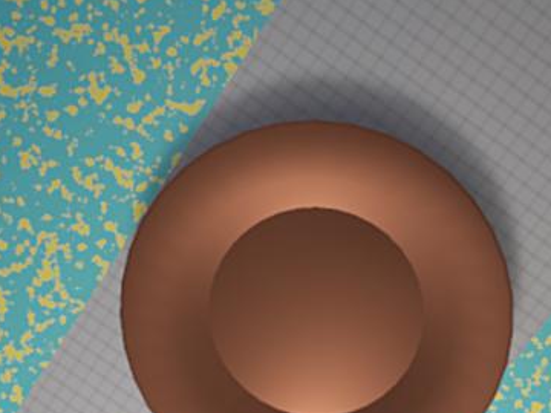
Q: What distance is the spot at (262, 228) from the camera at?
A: about 31.4 centimetres
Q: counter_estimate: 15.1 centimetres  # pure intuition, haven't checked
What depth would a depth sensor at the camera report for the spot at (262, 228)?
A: about 31.4 centimetres
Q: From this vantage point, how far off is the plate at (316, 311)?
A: about 31.1 centimetres
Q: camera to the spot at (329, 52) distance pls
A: about 30.4 centimetres
